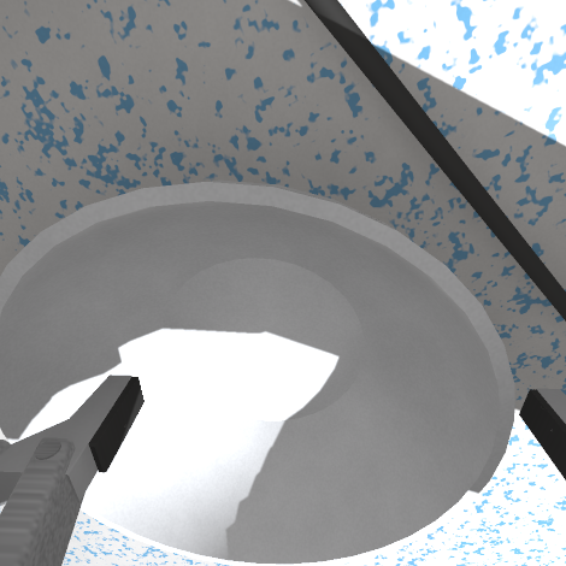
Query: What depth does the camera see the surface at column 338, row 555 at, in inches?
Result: 4.1 inches
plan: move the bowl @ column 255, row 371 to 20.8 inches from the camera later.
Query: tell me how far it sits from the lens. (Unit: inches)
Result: 4.6 inches
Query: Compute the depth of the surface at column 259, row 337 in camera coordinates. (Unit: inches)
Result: 4.4 inches
